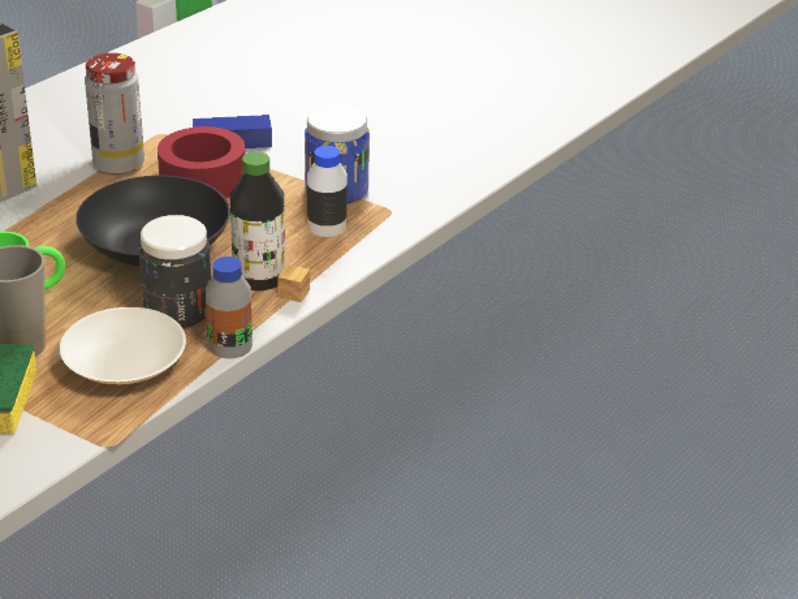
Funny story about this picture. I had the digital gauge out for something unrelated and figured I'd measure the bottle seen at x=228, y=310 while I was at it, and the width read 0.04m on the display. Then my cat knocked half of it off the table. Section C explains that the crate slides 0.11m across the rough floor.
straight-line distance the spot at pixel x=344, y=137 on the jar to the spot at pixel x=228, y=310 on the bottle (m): 0.29
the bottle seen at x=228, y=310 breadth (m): 0.04
